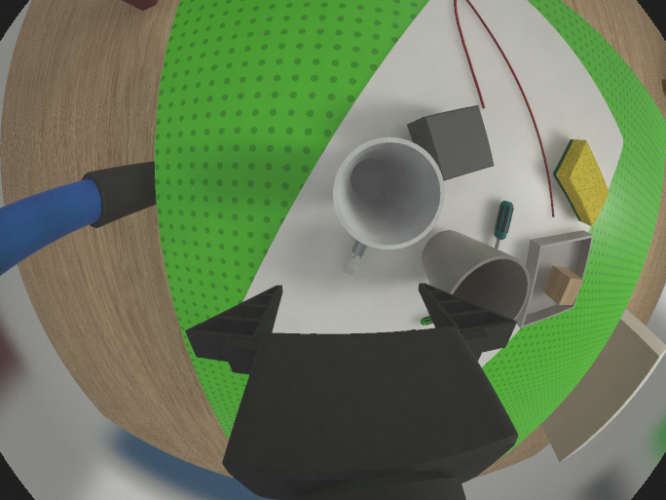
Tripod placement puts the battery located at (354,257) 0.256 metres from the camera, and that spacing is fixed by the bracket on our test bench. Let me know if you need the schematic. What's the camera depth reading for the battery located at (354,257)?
0.256 metres.
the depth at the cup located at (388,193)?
~0.234 metres.
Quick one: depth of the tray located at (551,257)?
~0.257 metres.
